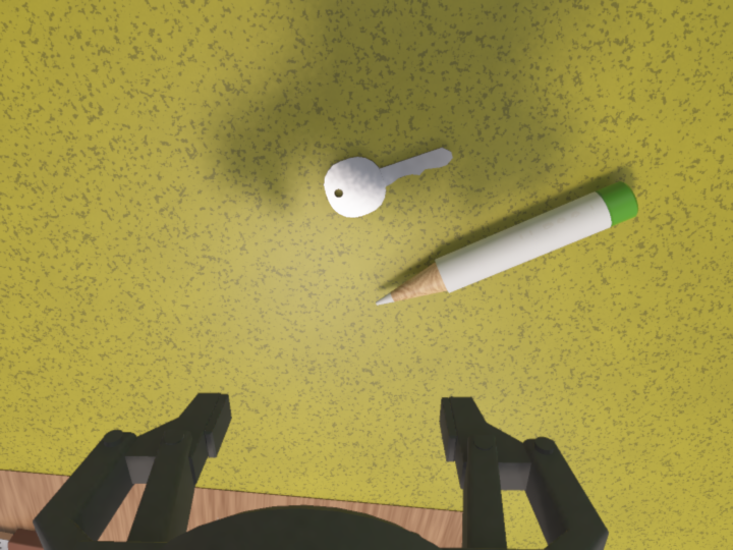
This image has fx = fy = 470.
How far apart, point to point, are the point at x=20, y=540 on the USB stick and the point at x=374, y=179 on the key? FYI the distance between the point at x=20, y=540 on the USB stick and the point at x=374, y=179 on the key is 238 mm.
238 mm.
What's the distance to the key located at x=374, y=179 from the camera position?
147 mm.
